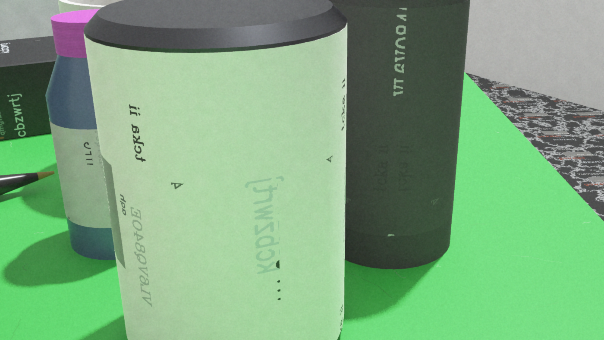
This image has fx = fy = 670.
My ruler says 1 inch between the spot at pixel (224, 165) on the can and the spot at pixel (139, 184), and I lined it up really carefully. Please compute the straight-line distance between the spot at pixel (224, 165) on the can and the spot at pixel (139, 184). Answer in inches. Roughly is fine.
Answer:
Using the given value, 1 inch.
